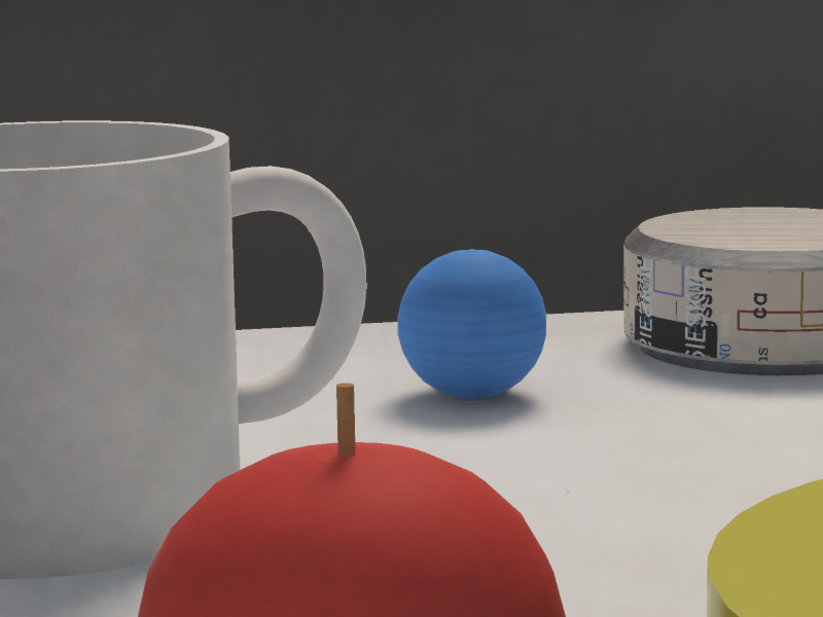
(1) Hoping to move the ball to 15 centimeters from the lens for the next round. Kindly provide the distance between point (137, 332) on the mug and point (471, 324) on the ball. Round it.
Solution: Around 14 centimeters
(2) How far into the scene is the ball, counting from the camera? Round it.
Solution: Around 54 centimeters
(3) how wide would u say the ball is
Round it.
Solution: Around 4 centimeters
